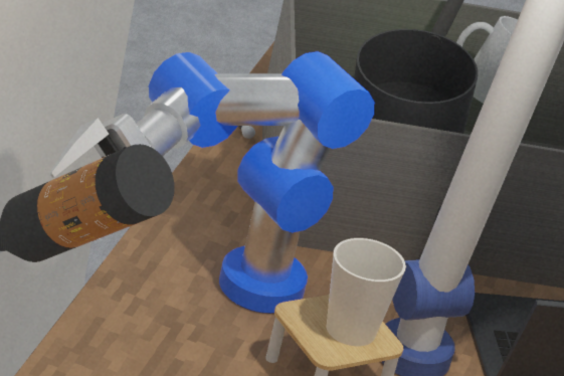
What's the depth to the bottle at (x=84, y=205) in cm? 255 centimeters
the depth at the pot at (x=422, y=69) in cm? 311 centimeters
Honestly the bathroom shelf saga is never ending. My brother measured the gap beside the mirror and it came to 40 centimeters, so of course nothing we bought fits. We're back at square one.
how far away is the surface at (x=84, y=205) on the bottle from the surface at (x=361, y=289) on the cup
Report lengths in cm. 37 centimeters
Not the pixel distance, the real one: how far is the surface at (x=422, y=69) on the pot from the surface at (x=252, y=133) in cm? 30 centimeters
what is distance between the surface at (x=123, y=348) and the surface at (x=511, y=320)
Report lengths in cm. 56 centimeters
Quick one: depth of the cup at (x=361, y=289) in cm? 267 centimeters
